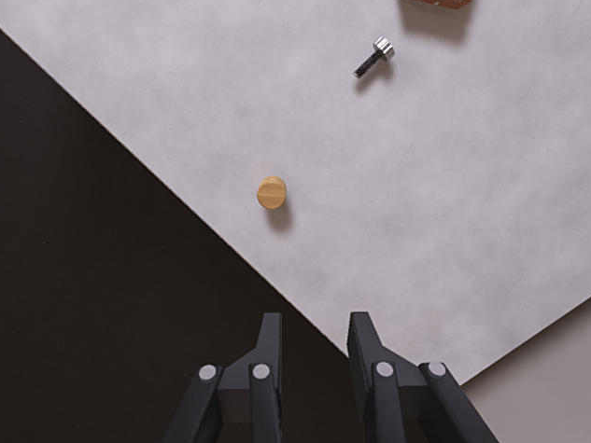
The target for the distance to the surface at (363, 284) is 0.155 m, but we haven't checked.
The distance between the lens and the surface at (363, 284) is 0.383 m.
